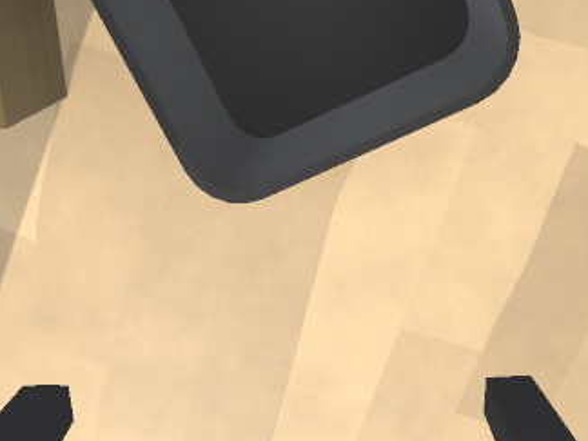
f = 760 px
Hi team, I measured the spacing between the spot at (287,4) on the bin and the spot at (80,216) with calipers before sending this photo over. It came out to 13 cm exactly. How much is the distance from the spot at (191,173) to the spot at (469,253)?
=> 14.7 cm
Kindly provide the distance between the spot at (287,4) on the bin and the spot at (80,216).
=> 13 cm
